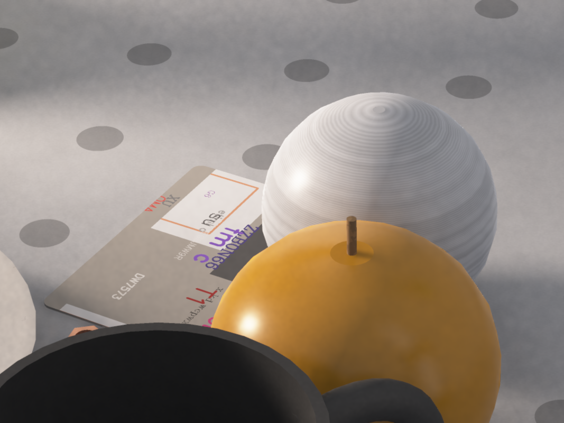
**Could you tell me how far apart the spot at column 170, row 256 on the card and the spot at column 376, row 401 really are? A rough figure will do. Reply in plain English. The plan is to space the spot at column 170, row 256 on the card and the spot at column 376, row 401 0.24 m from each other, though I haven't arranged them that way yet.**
They're about 0.18 m apart.

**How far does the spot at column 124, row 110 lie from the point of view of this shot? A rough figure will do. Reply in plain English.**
Roughly 0.77 m from the viewpoint.

